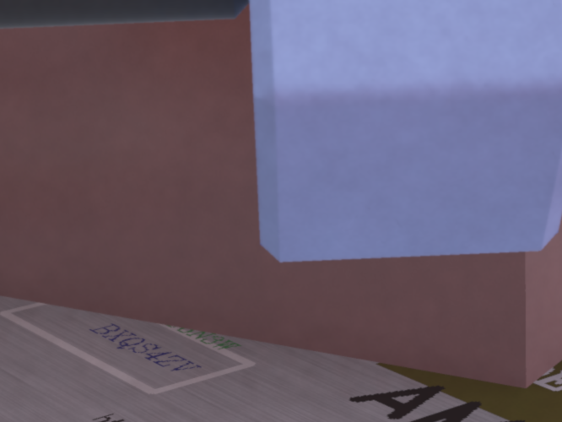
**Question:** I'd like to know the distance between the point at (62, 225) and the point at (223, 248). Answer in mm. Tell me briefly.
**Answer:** Around 67 mm.

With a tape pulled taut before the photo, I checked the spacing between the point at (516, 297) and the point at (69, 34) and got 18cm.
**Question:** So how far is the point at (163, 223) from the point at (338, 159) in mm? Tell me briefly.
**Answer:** 309 mm

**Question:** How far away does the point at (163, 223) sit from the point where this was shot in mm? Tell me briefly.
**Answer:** 597 mm from the camera.

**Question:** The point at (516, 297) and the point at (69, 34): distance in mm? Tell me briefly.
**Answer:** 180 mm

